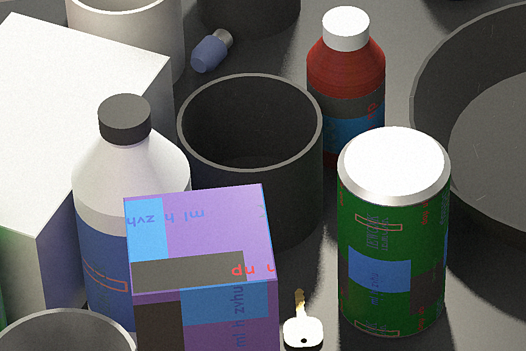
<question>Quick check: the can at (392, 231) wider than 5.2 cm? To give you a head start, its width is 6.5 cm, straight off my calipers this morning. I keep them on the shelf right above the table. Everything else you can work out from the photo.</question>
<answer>Yes</answer>
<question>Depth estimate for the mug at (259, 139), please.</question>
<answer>130 cm</answer>
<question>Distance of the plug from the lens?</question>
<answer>136.9 cm</answer>
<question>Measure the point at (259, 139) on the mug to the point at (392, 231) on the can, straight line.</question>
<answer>19.7 cm</answer>
